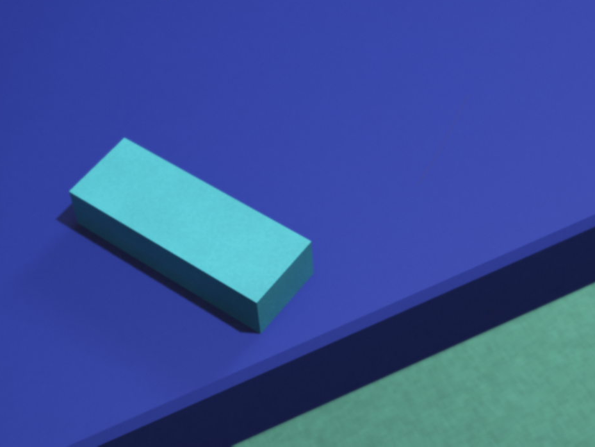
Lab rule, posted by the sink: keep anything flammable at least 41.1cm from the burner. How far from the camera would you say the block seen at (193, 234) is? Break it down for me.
Real span ≈ 2.5 cm
Edges: (165, 275), (217, 189)
Span in the image = √((217 − 165)² + (275 − 189)²) = 100 px
Focal length ≈ 1410 px
Distance = focal length × real span ÷ span in the image = 1410 × 2.5 ÷ 100 = 35.2 cm
